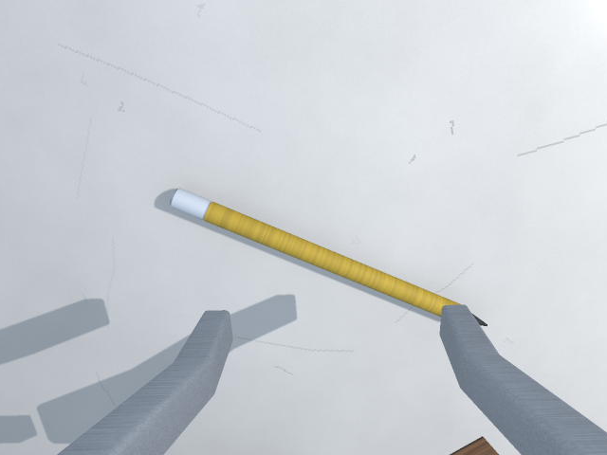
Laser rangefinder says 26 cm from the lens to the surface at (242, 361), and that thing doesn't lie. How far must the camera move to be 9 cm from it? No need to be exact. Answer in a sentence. Going by the figure you gave, it's 17 cm.
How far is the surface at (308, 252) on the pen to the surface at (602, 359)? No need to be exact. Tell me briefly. Straight line: 19 cm.
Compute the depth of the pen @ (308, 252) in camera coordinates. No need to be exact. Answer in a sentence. That's 22 cm.
